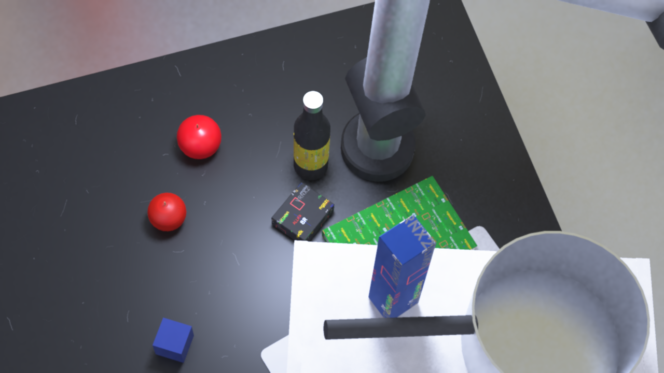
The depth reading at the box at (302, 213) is 6 ft.
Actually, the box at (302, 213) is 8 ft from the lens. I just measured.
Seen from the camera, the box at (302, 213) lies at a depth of 8 ft.
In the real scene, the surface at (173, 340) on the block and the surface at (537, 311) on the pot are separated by 3 ft, point to point.
